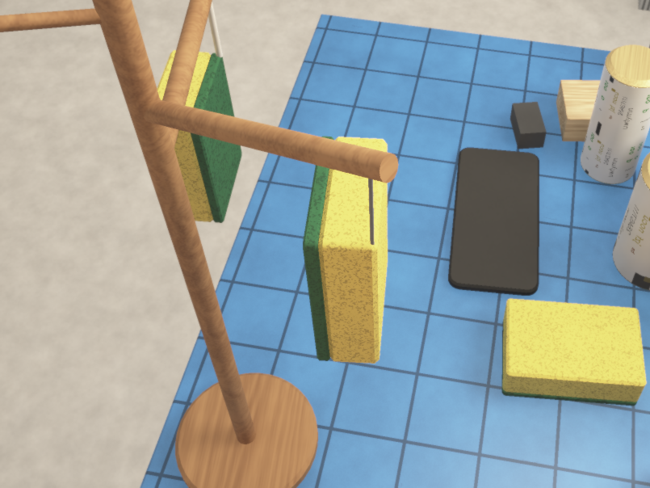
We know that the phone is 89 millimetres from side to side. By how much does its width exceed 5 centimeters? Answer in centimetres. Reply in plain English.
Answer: Going by the figure you gave, it's 3.9 centimeters.
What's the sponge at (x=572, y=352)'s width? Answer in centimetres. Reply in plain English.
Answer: 8.5 centimeters wide.
